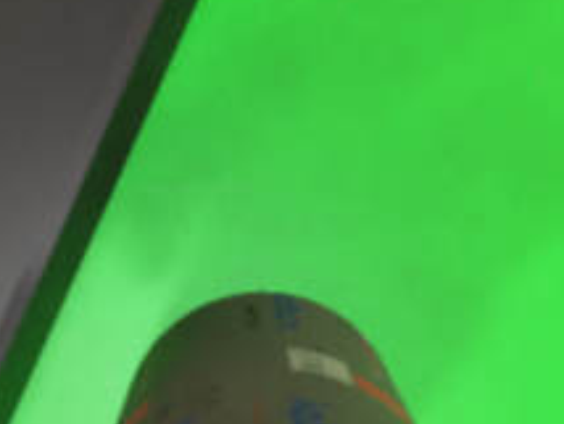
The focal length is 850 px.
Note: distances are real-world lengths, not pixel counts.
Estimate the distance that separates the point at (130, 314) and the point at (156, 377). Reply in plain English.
The distance is about 4.8 cm.
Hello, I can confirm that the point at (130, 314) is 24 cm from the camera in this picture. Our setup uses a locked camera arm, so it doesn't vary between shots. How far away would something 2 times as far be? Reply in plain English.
That comes to 48 cm.
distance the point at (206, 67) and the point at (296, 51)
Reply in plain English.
I get 2.5 cm.
